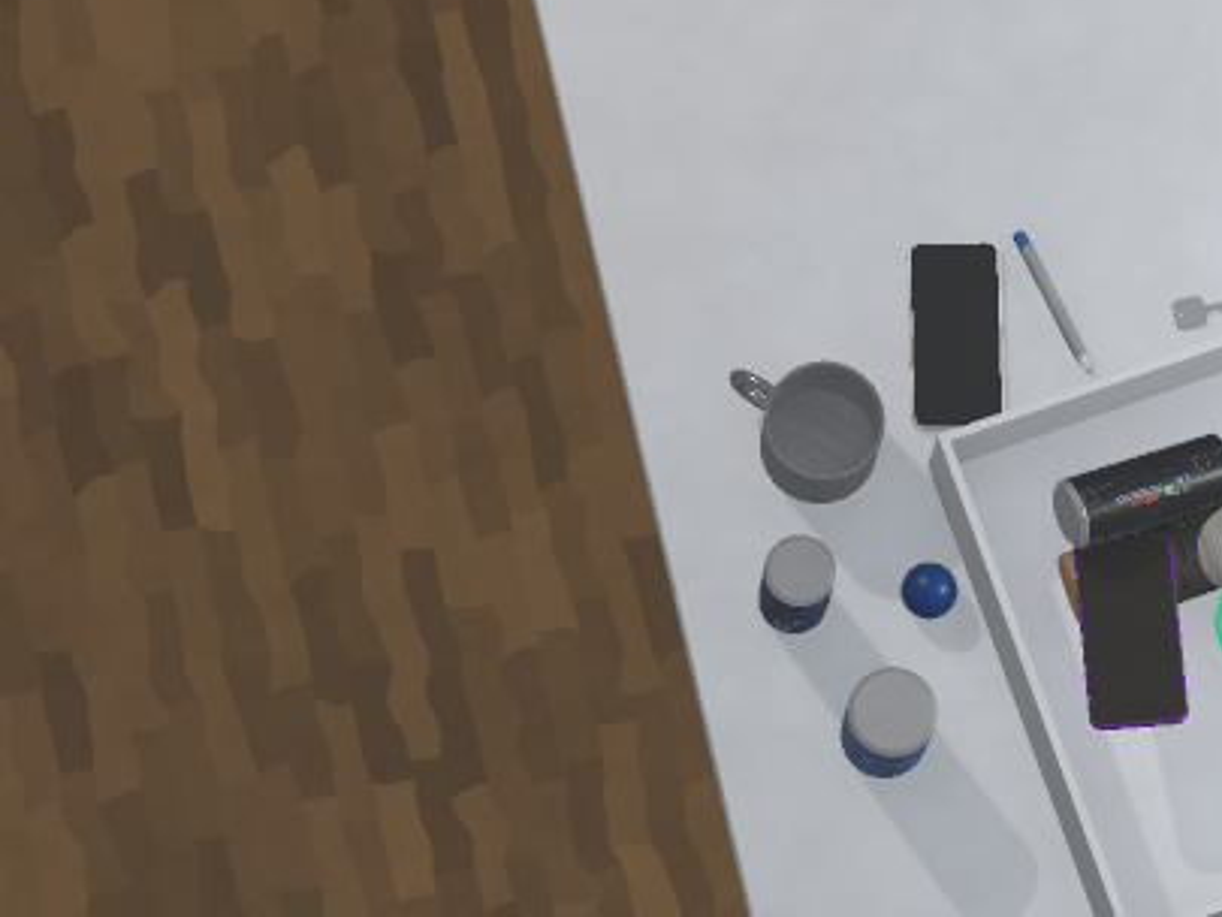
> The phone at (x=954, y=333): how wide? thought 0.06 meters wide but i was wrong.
0.07 meters
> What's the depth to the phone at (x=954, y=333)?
4.65 meters
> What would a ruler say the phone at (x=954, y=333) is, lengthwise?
0.14 meters
